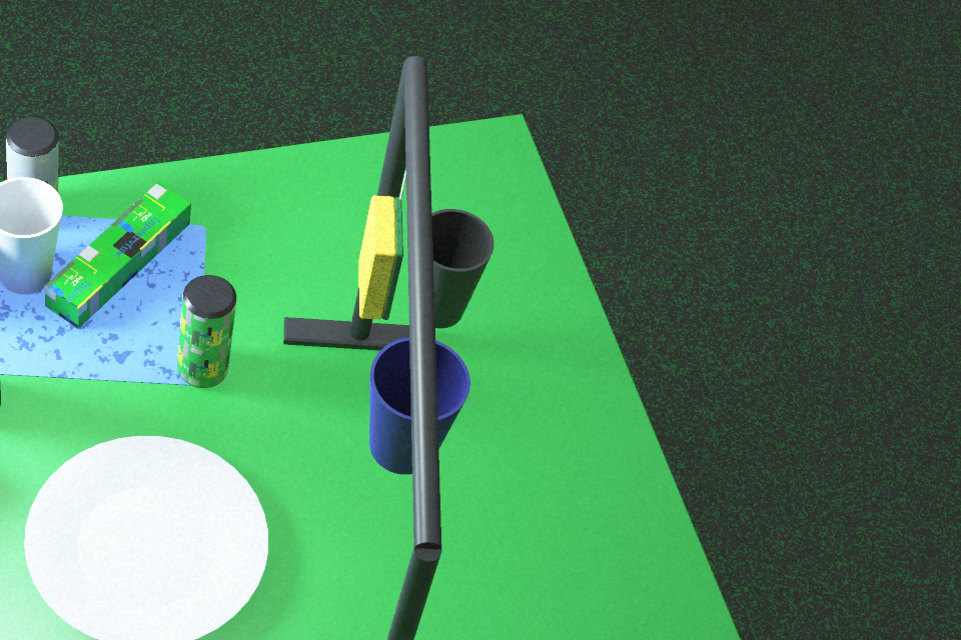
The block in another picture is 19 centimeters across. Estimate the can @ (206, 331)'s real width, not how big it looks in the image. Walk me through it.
Distance from the camera: about 203.1 cm
Edges: (180, 328), (231, 334)
Span in pixels = sqrt((231 - 180)^2 + (334 - 328)^2) = 51 px
Focal length: about 2030 px
Actual span = distance from the camera * span in pixels / focal length = 203.1 * 51 / 2030 = 5.1 cm
